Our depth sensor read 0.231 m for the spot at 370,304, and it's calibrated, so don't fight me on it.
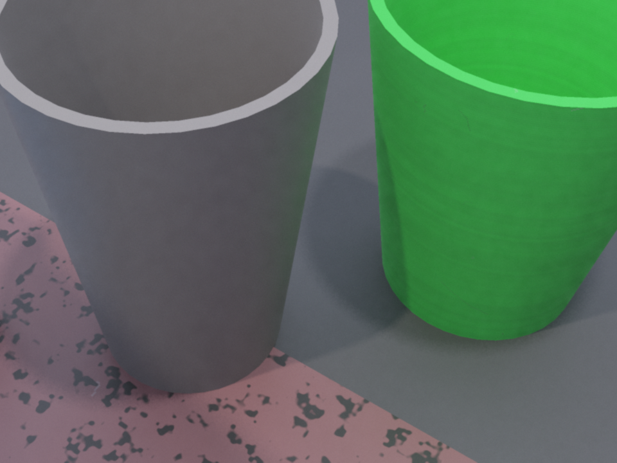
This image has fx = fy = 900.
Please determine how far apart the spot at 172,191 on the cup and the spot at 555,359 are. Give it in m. about 0.116 meters
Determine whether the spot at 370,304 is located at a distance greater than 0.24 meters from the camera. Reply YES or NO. NO
